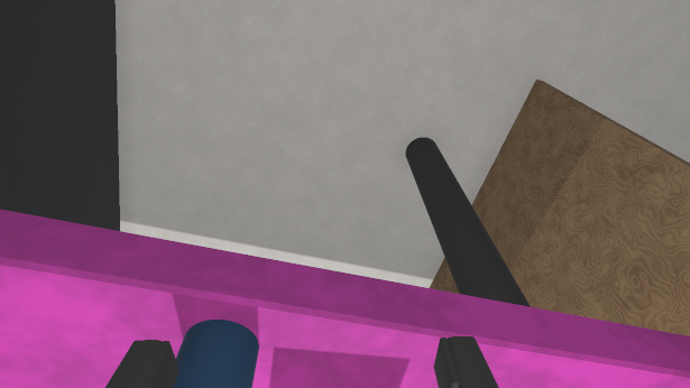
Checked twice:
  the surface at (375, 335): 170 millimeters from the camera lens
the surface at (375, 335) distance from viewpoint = 170 millimeters
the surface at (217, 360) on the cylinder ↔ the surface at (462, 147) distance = 1038 millimeters
